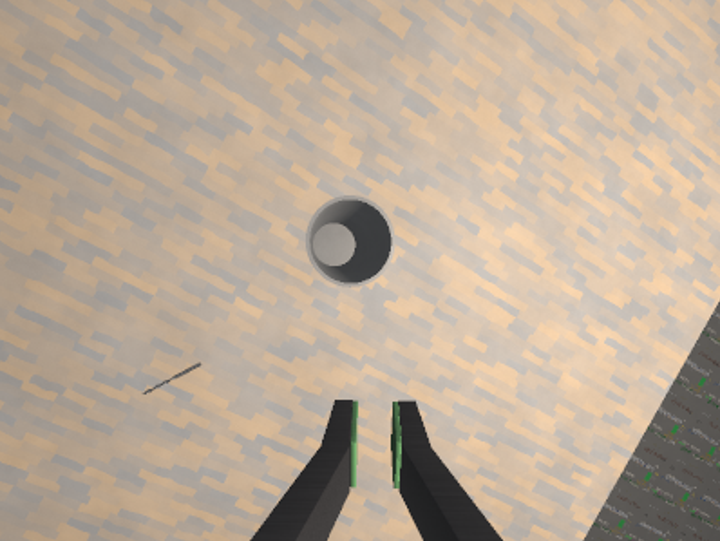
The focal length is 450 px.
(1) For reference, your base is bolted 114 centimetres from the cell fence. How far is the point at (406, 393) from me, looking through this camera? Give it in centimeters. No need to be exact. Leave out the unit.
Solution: 47
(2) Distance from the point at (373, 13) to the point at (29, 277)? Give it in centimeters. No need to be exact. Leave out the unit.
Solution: 40
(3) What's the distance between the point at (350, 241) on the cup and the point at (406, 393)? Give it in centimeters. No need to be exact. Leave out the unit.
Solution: 17
